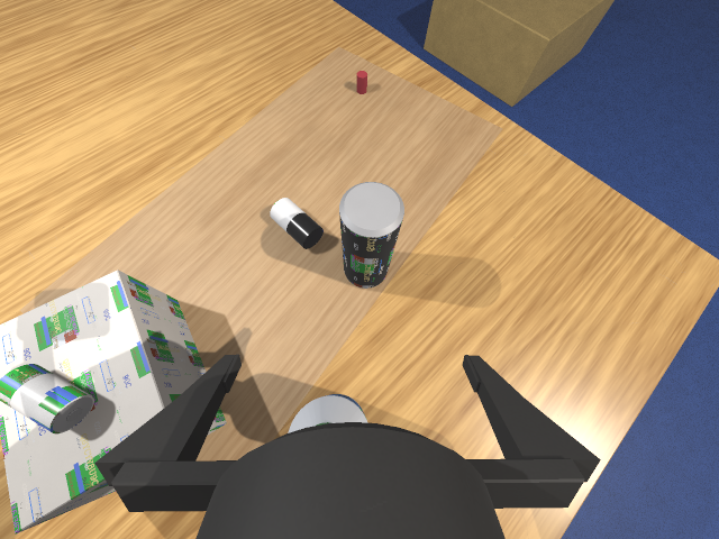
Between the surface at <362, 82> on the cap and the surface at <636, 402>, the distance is 53.5 cm.
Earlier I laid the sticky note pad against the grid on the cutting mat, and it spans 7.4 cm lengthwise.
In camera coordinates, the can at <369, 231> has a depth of 22.8 cm.
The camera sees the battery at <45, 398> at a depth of 19.2 cm.
